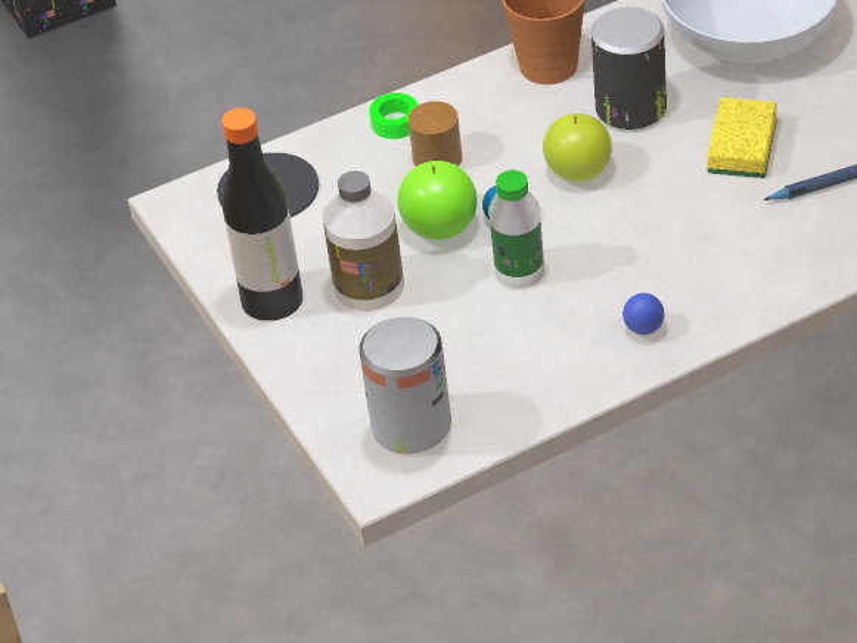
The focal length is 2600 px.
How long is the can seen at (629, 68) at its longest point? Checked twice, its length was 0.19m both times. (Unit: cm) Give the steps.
True size ≈ 19.0 cm (given)
There's nothing to calculate: the length is 19.0 cm.
